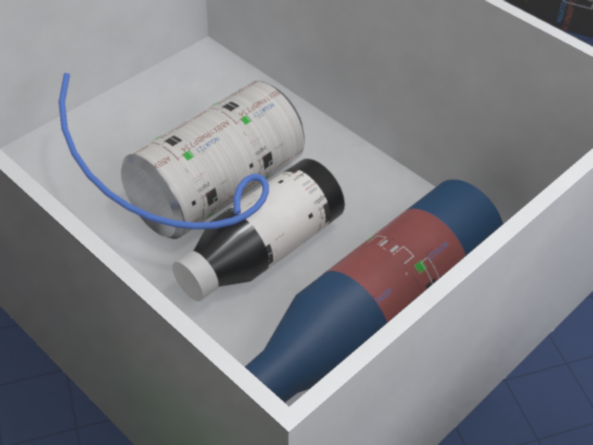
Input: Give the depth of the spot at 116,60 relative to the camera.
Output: 73.8 centimetres.
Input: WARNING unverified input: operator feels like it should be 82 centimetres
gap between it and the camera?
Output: 73.8 centimetres.
